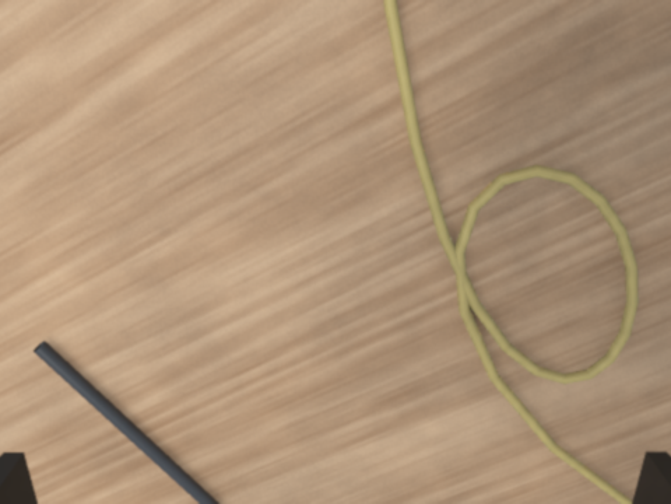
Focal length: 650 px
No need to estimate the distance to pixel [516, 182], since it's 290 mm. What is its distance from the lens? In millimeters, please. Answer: 290
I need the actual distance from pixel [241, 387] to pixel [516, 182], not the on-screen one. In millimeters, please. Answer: 172
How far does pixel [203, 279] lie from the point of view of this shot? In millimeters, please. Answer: 313
